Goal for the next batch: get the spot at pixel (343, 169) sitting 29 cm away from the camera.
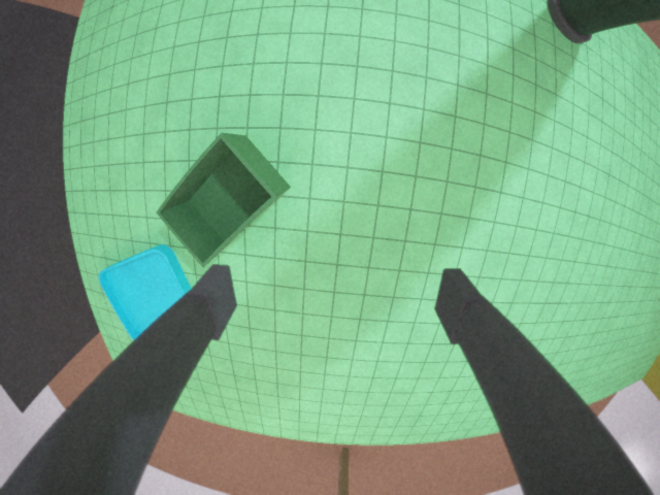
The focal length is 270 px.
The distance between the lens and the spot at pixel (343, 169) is 30 cm.
